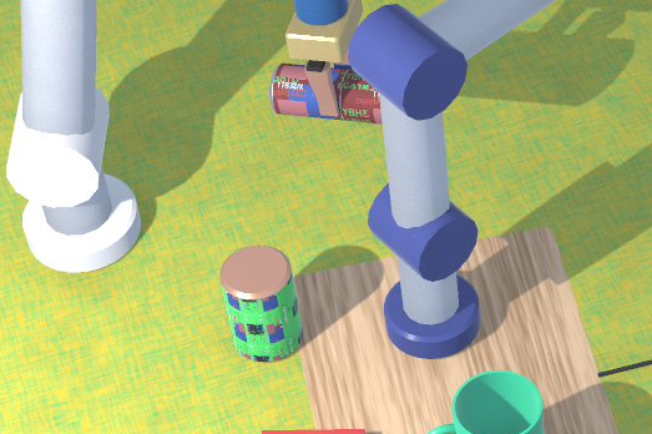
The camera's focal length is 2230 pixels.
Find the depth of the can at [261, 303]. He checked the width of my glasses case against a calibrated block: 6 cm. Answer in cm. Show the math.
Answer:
True span: about 7.3 cm
Edge pixels: (227, 311), (296, 296)
Apparent span = sqrt((296 - 227)^2 + (311 - 296)^2) = 71 px
Distance from the camera = focal length * true span / apparent span = 2230 * 7.3 / 71 = 229.3 cm
